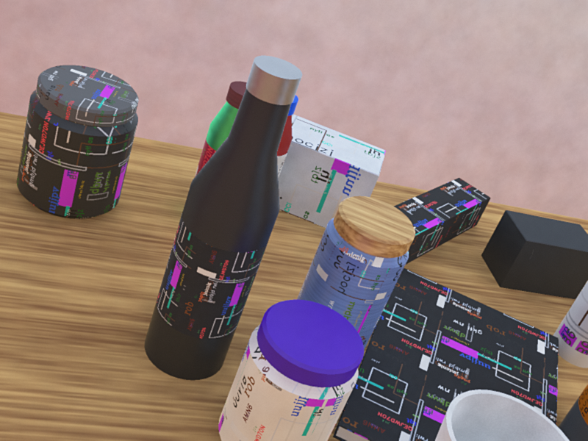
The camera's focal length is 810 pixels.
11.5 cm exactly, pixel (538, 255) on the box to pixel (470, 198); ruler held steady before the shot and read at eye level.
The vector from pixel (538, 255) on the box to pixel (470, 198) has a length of 11.5 cm.
